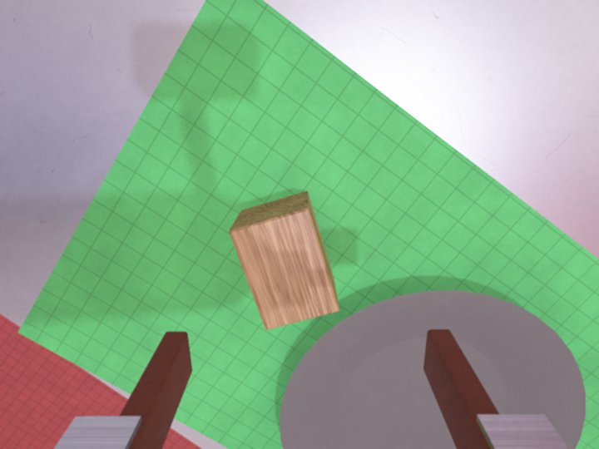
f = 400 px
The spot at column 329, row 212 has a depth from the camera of 0.27 metres.
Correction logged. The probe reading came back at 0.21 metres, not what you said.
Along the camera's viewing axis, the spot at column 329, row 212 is 0.21 metres out.
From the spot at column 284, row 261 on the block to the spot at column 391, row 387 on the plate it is 0.12 metres.
